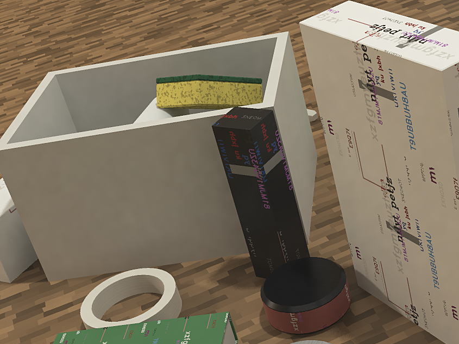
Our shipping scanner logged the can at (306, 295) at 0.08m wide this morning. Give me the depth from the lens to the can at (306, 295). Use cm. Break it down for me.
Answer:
Actual size ≈ 8.0 cm (from the question)
Edges: (263, 306), (348, 285)
Size in the image = √((348 − 263)² + (306 − 285)²) = 88 px
Focal length ≈ 920 px
Depth = focal length × actual size ÷ size in the image = 920 × 8.0 ÷ 88 = 83.6 cm
